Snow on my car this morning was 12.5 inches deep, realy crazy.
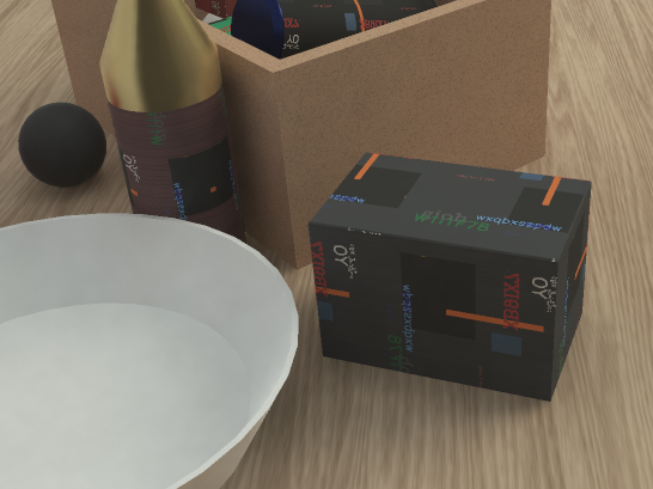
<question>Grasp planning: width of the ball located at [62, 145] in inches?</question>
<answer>2.1</answer>
